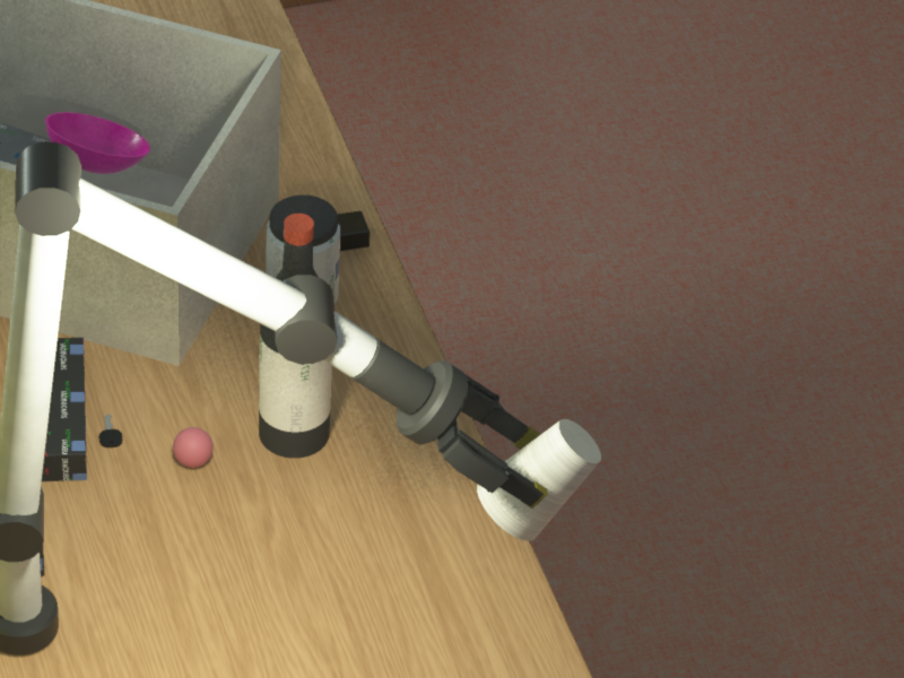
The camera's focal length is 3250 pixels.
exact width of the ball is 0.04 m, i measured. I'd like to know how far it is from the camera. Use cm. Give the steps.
Real span ≈ 4.0 cm (as stated)
Edges: (173, 447), (213, 447)
Apparent span = 213 - 173 = 40 px
Distance = focal length × real span / apparent span = 3250 × 4.0 / 40 = 325.0 cm
